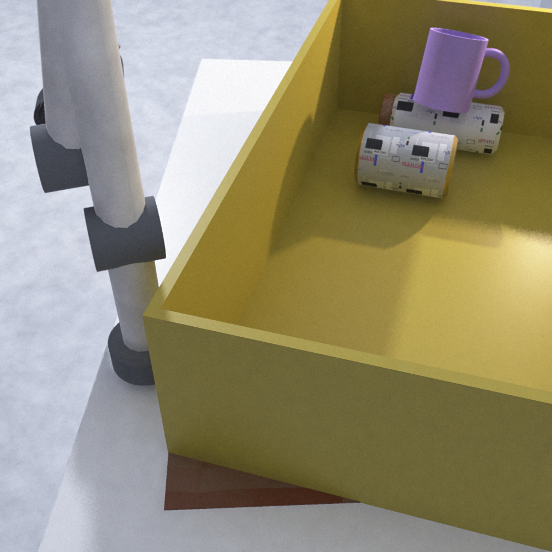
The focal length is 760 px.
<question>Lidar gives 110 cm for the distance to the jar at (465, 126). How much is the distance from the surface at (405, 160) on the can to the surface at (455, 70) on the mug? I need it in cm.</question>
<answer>14</answer>
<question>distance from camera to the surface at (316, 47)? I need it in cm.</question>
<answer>101</answer>
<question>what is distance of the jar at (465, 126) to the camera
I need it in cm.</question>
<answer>110</answer>
